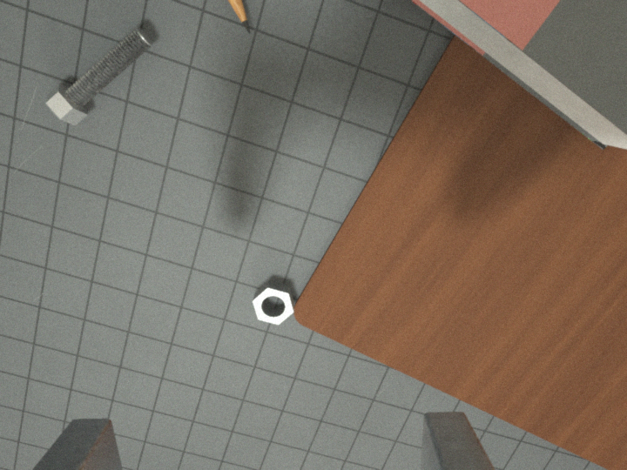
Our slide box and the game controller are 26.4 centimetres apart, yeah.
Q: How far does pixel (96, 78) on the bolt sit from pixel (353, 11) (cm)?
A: 9.8
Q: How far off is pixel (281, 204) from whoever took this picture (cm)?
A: 19.3
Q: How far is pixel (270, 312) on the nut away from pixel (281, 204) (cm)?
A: 5
